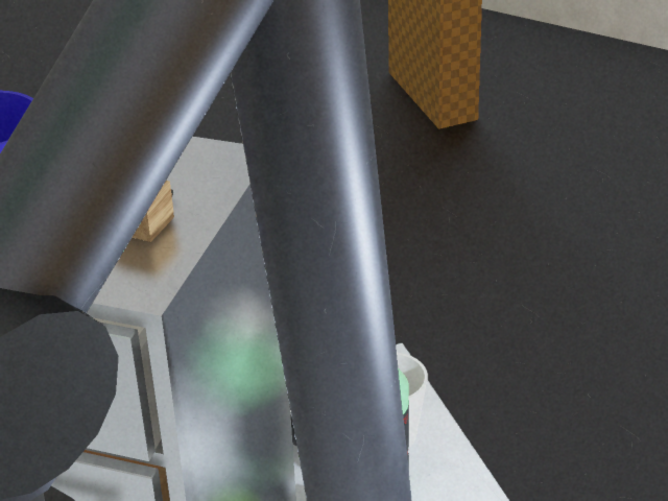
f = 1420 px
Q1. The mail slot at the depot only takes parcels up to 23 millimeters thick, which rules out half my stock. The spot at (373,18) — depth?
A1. Approximately 3796 millimeters

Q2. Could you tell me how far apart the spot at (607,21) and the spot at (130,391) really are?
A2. Approximately 2830 millimeters

